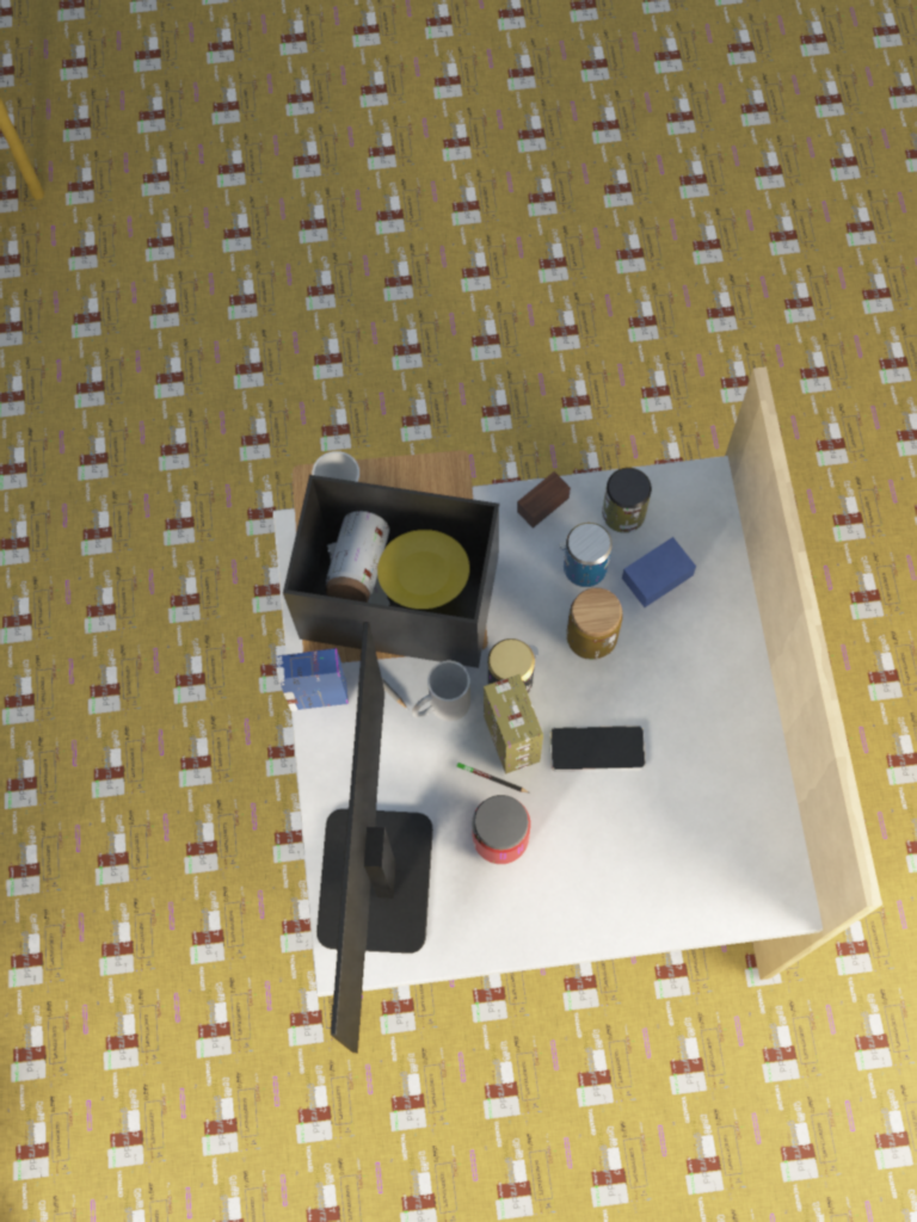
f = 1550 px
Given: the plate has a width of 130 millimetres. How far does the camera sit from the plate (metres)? 2.23 meters.
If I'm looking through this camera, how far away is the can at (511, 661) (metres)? 2.2 meters.
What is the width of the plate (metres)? 0.13 meters.
